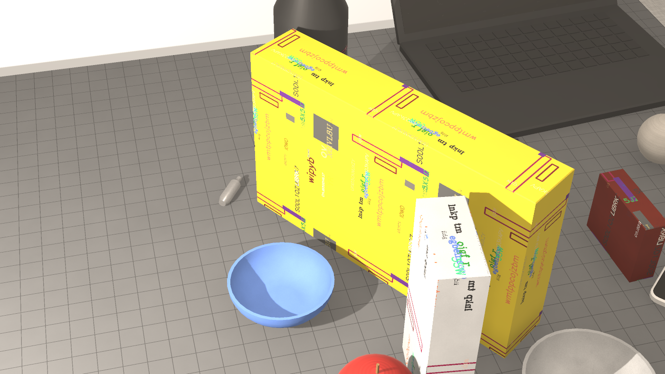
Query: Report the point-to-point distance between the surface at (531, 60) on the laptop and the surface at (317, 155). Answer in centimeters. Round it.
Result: about 43 cm
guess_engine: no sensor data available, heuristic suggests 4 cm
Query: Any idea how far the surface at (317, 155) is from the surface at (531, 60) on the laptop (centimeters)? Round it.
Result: about 43 cm
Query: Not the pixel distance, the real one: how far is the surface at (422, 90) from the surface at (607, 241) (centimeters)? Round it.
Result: about 32 cm
